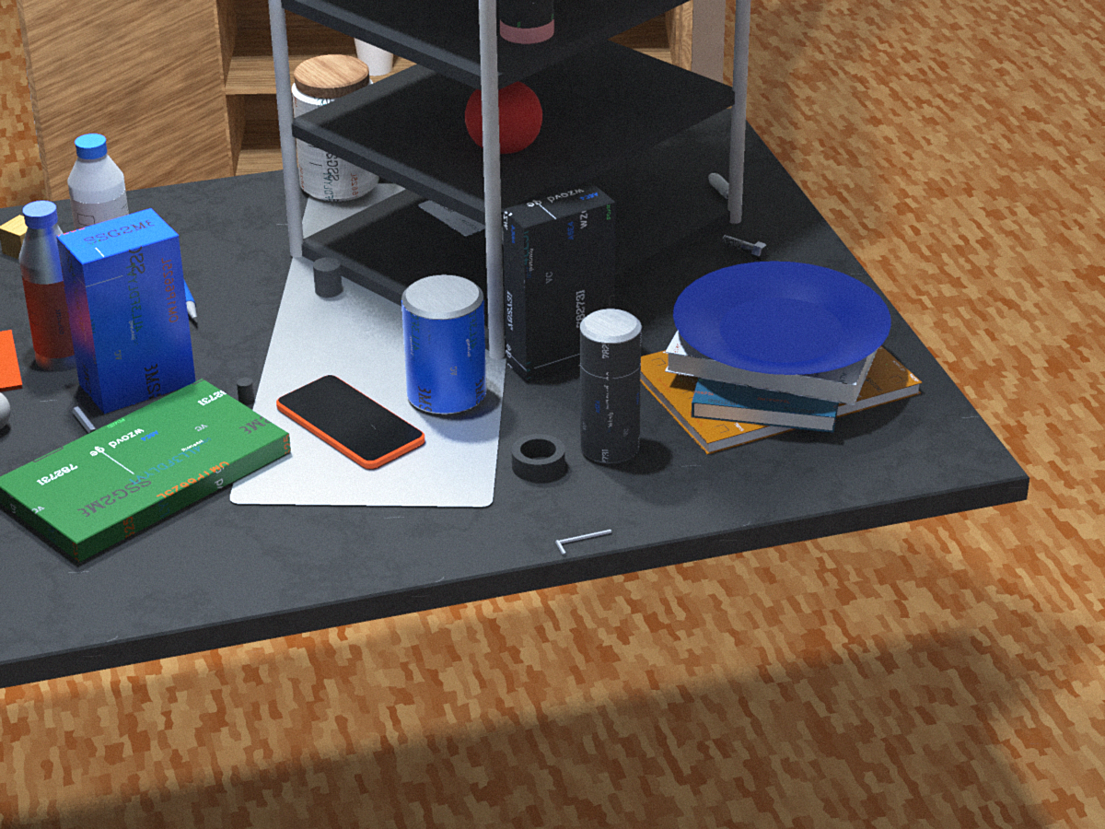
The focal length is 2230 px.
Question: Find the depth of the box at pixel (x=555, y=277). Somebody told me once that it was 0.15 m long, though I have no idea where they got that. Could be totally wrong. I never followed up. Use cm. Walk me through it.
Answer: True size ≈ 17.3 cm
Edges: (558, 193), (563, 371)
Apparent size = √((563 − 558)² + (371 − 193)²) = 178 px
Depth = focal length × true size ÷ apparent size = 2230 × 17.3 ÷ 178 = 216.7 cm
